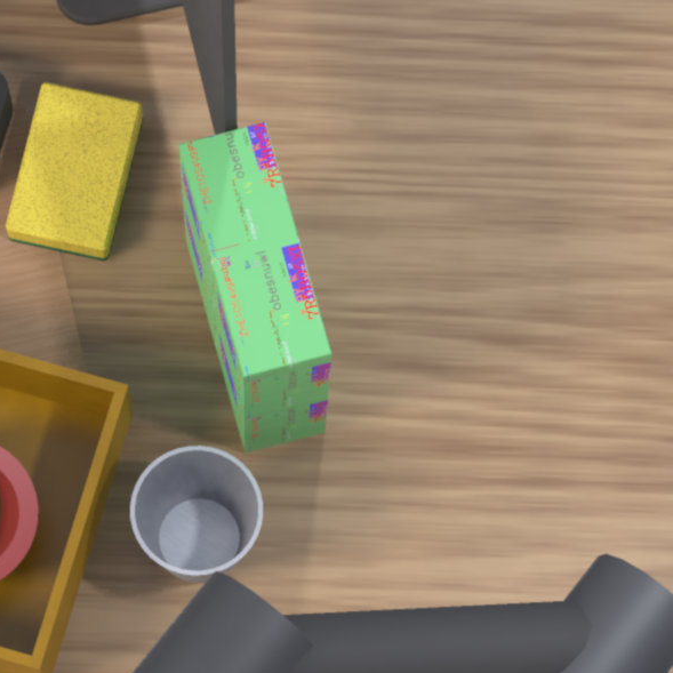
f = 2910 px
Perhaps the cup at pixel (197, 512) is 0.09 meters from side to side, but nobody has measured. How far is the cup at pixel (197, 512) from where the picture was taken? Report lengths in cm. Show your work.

Real span ≈ 8.9 cm
Endpoints: (145, 469), (247, 551)
Span in pixels = √((247 - 145)² + (551 - 469)²) = 131 px
Depth = focal length × real span / span in pixels = 2910 × 8.9 / 131 = 197.7 cm
